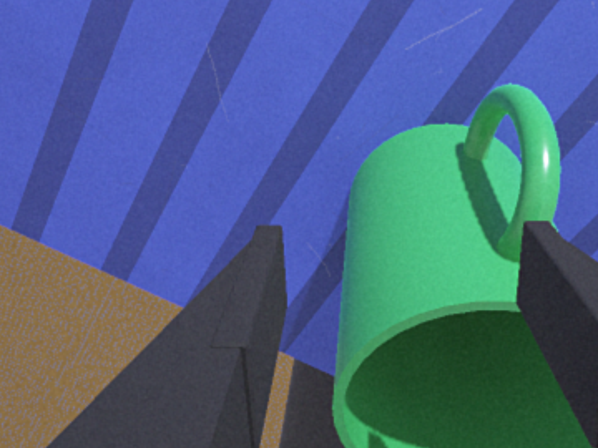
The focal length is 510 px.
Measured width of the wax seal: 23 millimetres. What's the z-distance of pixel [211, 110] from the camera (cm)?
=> 22.4
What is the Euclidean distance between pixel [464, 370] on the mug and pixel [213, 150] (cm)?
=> 14.3
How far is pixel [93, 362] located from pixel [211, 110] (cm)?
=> 154.8
